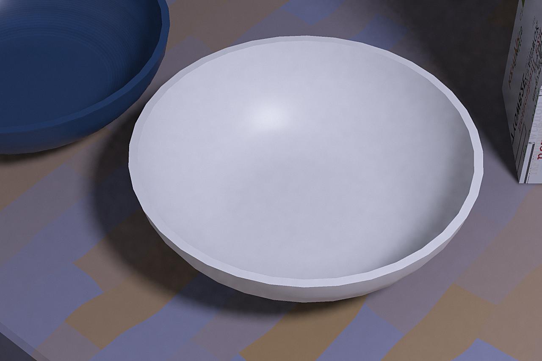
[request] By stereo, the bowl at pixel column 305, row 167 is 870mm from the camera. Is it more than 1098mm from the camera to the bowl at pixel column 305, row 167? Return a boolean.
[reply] False
